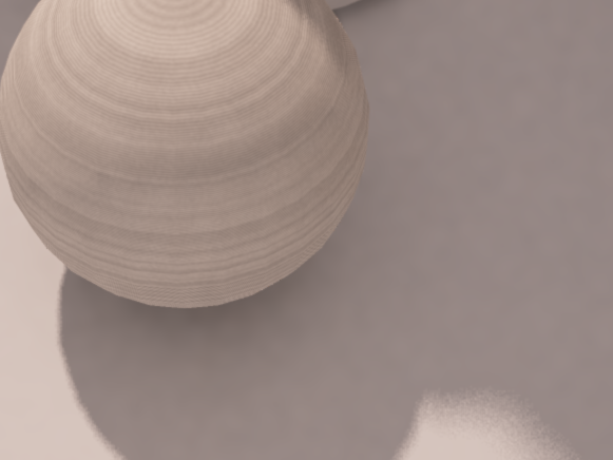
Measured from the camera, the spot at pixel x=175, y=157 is 0.188 m away.
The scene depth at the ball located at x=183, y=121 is 0.187 m.
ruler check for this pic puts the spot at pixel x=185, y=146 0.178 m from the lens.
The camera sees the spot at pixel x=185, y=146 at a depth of 0.178 m.
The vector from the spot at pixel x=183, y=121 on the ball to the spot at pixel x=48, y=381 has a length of 0.063 m.
